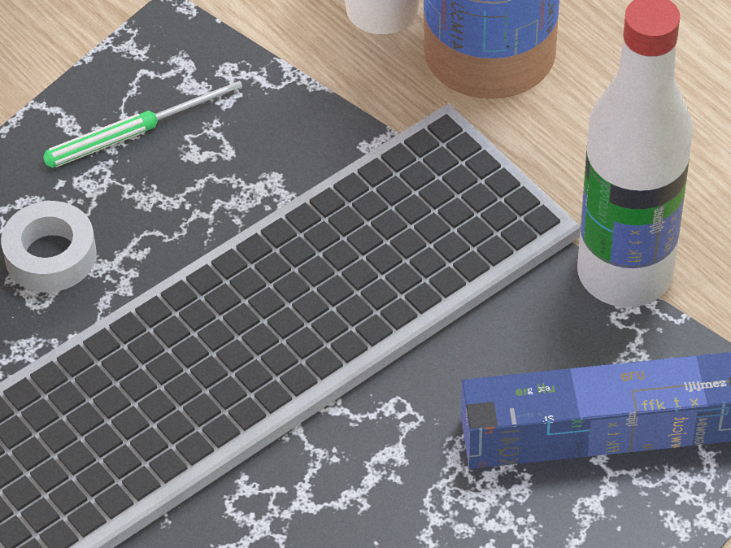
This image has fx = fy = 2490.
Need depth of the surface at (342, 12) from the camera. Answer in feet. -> approx. 5.5 feet
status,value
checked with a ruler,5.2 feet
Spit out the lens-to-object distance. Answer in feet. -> 5.2 feet
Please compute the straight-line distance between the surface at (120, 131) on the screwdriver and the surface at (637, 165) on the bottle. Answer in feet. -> approx. 1.1 feet
